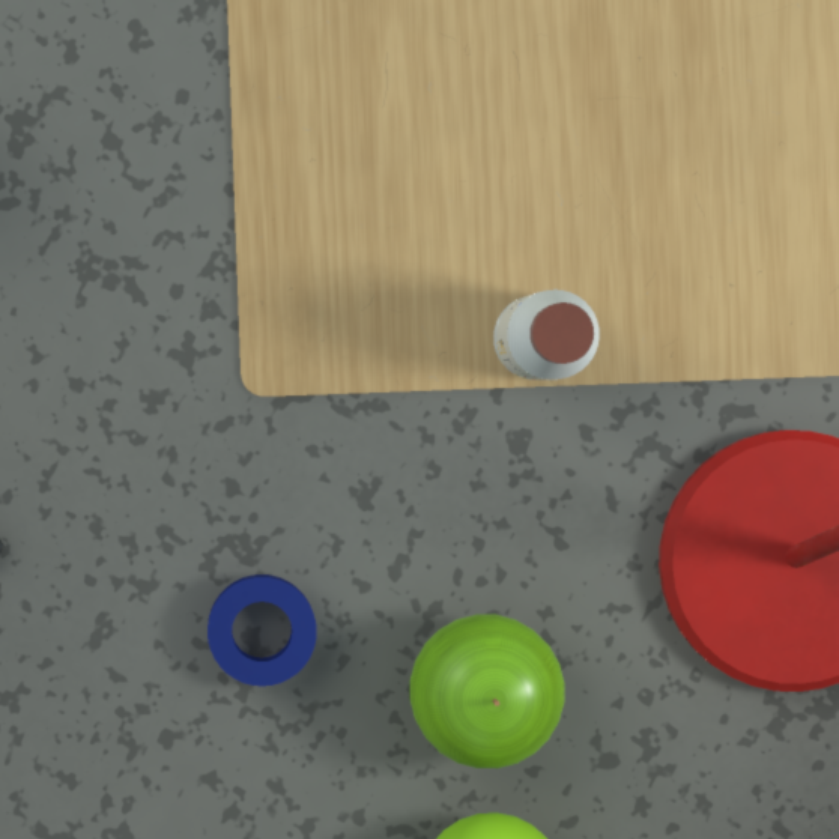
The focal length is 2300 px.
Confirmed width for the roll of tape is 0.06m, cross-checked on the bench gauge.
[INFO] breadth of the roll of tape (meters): 0.06
